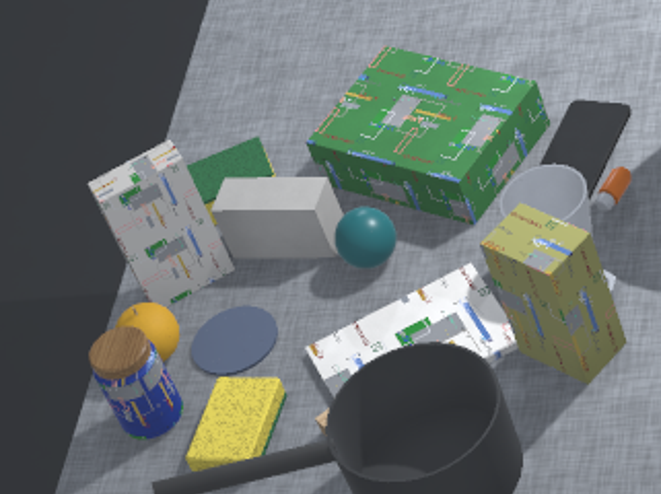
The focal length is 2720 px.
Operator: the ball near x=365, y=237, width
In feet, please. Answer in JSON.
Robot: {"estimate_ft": 0.2}
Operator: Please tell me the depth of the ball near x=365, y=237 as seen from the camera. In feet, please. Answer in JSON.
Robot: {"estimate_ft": 9.2}
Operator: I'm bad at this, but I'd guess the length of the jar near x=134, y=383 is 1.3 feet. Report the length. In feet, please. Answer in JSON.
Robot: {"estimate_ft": 0.4}
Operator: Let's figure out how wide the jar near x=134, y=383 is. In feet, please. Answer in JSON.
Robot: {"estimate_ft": 0.2}
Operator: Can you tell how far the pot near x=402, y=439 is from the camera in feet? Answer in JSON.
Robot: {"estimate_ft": 8.7}
